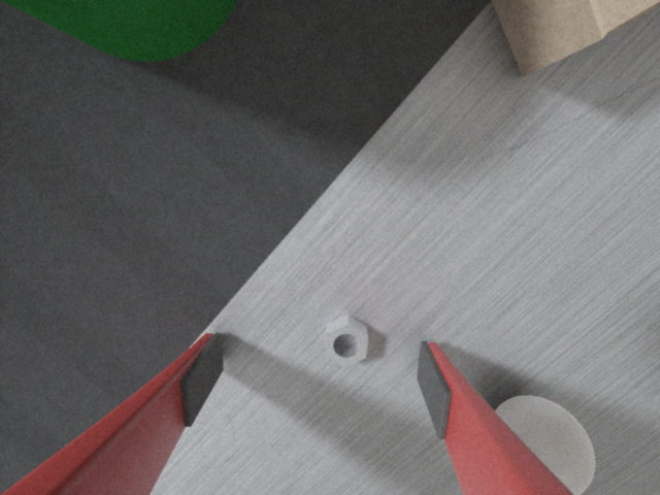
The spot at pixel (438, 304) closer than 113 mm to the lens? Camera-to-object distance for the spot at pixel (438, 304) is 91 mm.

yes

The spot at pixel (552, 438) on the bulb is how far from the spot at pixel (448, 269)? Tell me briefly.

Straight line: 47 mm.

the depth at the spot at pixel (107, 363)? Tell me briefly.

98 mm.

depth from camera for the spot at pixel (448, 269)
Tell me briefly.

The depth is 88 mm.

